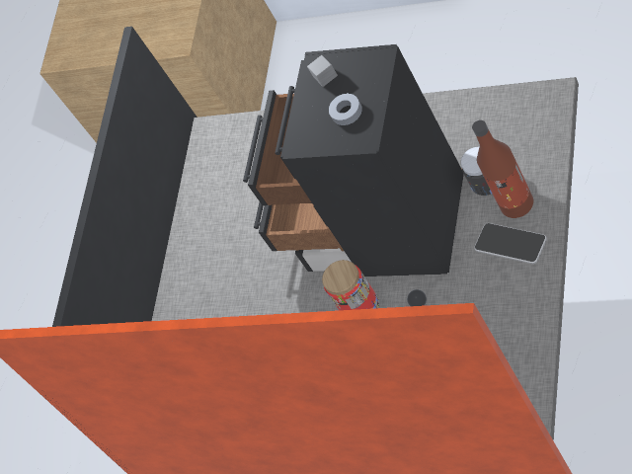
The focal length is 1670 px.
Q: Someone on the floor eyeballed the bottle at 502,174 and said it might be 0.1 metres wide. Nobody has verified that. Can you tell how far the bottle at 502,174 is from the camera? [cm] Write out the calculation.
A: Actual size ≈ 7.2 cm
Endpoints: (483, 176), (514, 161)
Apparent size = sqrt((514 - 483)^2 + (176 - 161)^2) = 34 px
Distance from the camera = focal length * actual size / apparent size = 1670 * 7.2 / 34 = 353.6 cm
